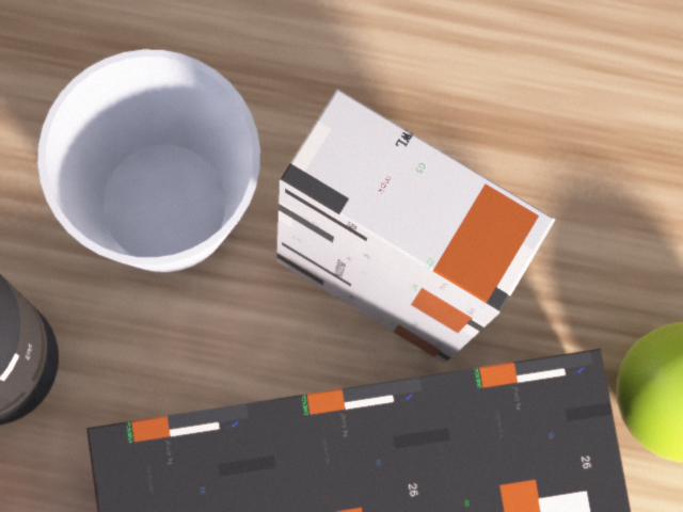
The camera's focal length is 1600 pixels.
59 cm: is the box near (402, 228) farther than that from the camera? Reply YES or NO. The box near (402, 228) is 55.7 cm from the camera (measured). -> NO.
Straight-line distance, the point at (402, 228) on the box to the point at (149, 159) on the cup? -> About 21 cm.
